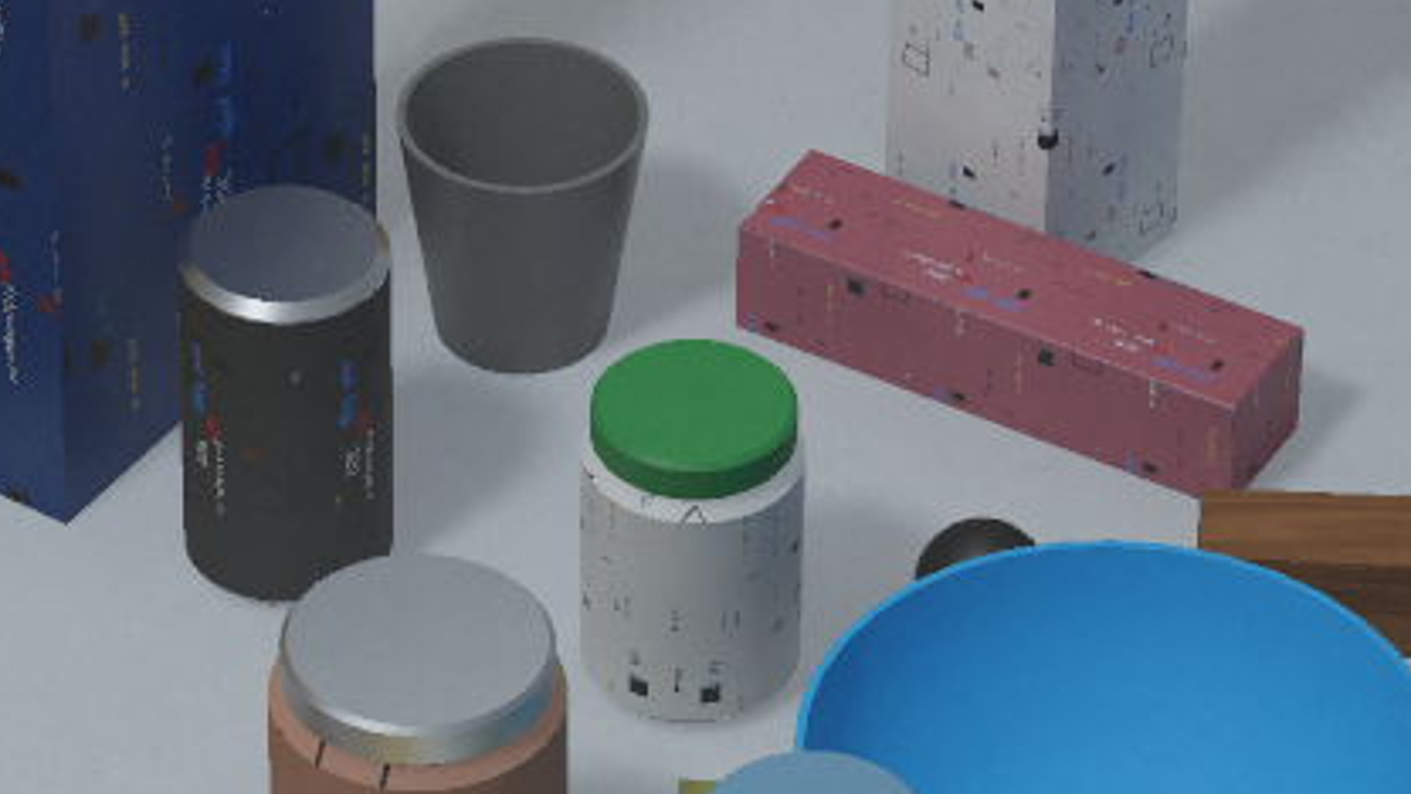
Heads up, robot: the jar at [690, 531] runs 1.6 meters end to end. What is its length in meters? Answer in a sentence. About 0.12 meters, going by the photo. Is 1.6 meters a typo?
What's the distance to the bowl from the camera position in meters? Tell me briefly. Estimated at 2.87 meters.
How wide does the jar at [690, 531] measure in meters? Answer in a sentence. It measures about 0.07 meters.
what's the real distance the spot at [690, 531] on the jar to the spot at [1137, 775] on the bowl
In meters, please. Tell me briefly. Close to 0.16 meters.
